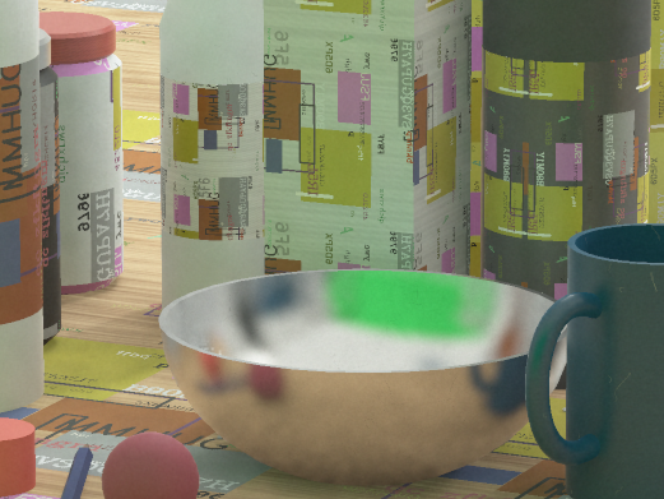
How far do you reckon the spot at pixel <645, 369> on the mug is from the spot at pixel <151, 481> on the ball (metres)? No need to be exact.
0.2 m

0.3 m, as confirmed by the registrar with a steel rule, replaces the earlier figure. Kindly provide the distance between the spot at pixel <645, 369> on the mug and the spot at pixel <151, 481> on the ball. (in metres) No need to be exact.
0.3 m

